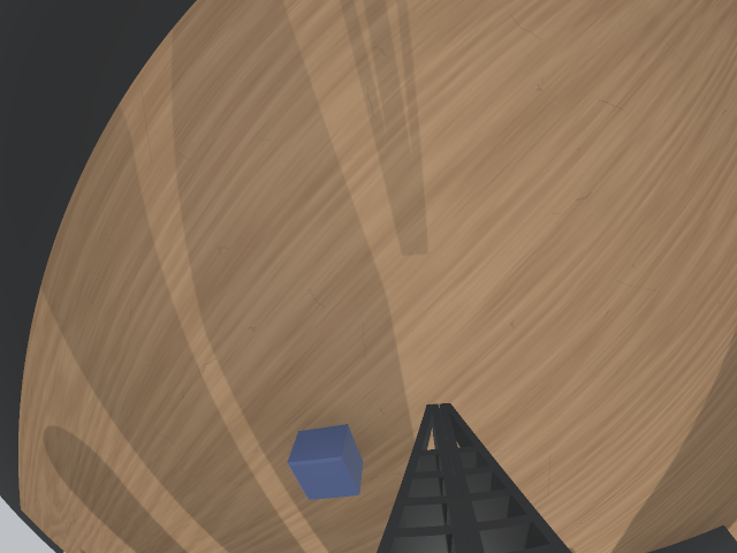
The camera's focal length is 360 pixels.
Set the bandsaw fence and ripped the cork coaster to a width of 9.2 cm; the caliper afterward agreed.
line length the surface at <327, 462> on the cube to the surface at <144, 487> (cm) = 15.6
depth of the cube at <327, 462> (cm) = 12.5
